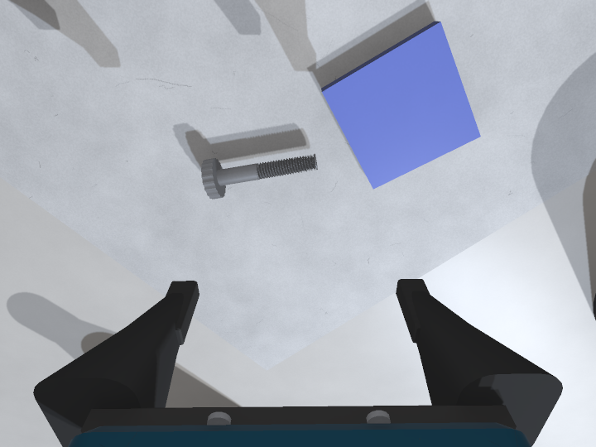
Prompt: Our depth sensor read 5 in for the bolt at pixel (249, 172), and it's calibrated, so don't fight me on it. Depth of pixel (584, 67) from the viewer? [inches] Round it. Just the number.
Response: 5

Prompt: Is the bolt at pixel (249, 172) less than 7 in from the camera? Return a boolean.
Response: true

